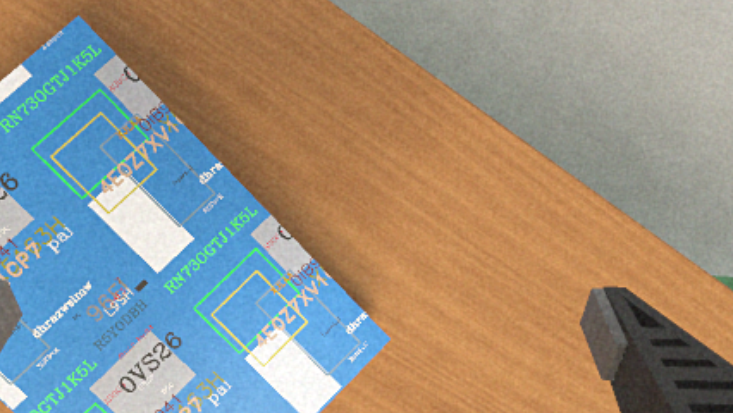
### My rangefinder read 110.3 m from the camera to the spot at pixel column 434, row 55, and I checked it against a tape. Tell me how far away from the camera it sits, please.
I think there's been a mix-up: it looks like 110.3 centimetres, not 110.3 m.

